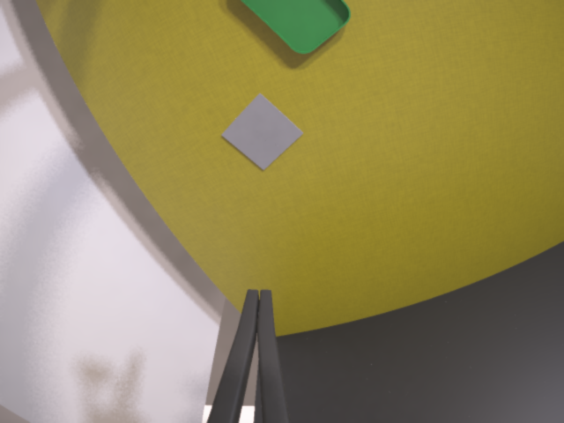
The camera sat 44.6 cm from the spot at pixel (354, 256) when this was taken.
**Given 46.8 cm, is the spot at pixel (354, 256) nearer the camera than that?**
yes

